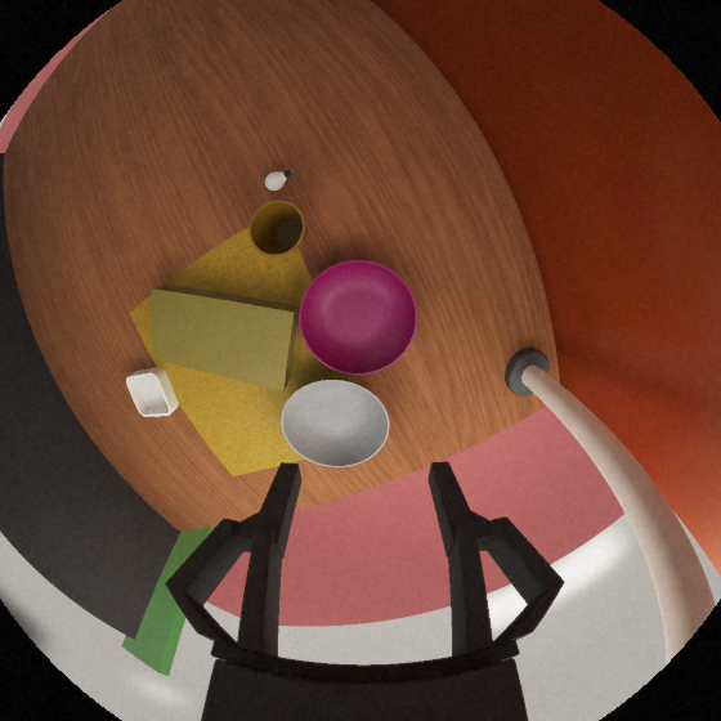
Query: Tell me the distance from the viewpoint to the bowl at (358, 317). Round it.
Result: 15 inches.
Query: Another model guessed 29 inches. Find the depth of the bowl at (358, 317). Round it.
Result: 15 inches.
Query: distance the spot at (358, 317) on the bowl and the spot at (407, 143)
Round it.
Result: 11 inches.
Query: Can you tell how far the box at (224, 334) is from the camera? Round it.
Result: 14 inches.
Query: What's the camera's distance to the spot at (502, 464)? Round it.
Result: 56 inches.
